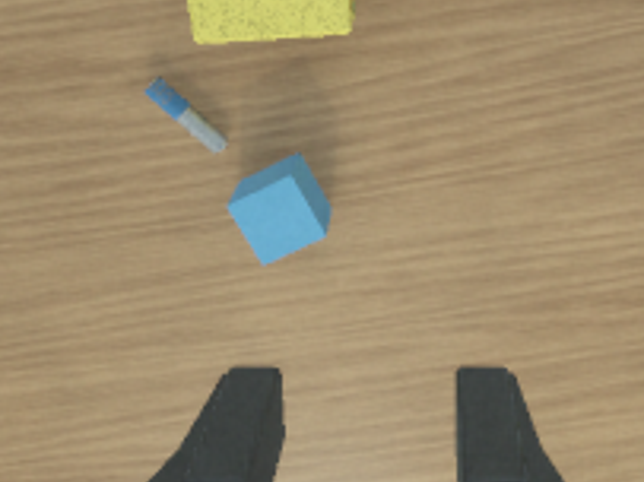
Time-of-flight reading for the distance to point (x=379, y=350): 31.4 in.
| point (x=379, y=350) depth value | 31.4 in |
